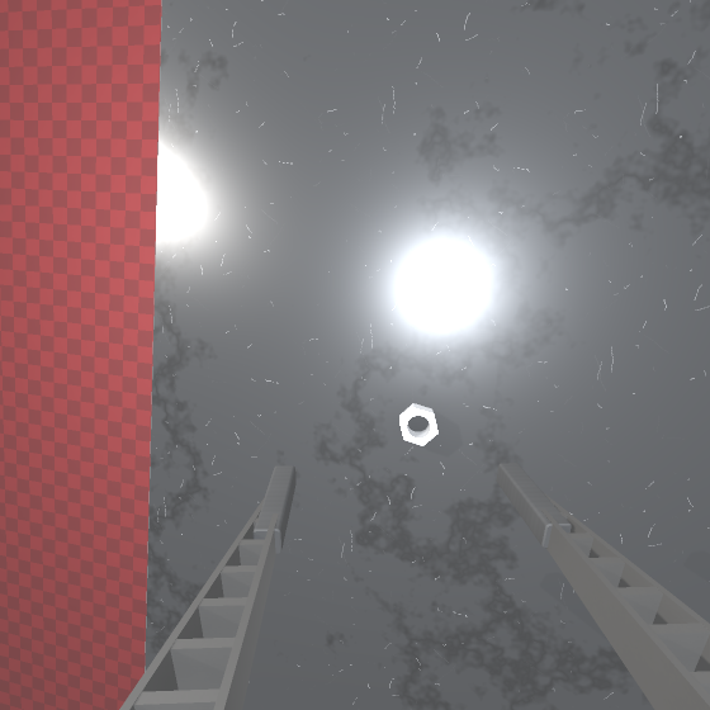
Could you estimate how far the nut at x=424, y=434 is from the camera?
I'd say 0.241 meters.
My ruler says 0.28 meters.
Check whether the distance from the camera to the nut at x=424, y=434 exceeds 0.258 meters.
Yes
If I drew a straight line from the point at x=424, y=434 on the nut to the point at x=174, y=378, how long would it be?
0.247 meters
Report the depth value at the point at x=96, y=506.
1.22 meters.
